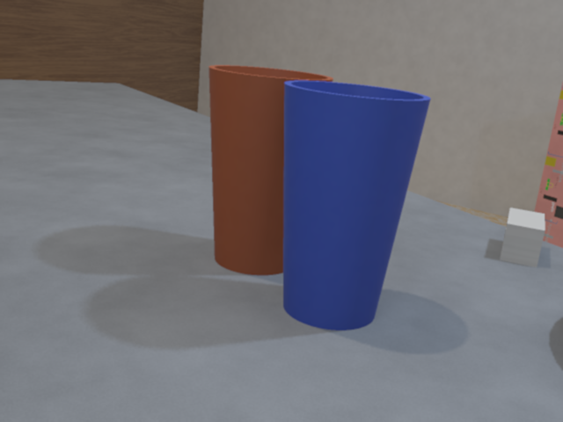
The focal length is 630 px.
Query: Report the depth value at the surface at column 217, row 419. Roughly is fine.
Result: roughly 9 inches
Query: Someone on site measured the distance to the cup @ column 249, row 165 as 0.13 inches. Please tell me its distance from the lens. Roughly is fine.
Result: I think there's been a mix-up: it looks like 13 inches, not 0.13 inches.
